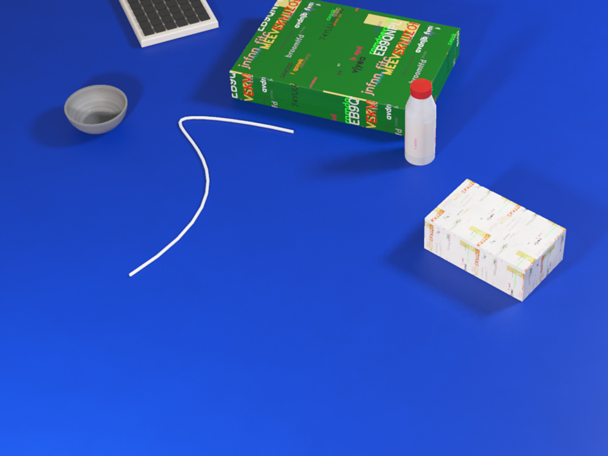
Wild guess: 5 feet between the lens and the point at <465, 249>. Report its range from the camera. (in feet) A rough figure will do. ~6 feet
